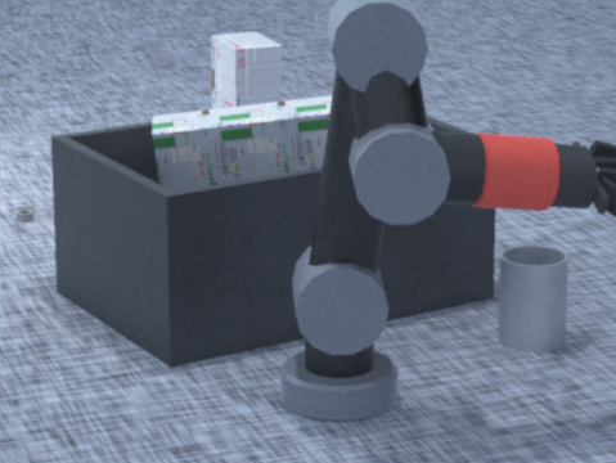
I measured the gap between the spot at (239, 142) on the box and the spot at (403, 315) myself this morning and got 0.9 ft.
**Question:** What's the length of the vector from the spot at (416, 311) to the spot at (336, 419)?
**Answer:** about 1.1 ft

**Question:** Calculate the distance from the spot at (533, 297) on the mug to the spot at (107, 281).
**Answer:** about 1.6 ft

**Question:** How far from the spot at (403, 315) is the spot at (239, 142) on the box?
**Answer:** 0.9 ft

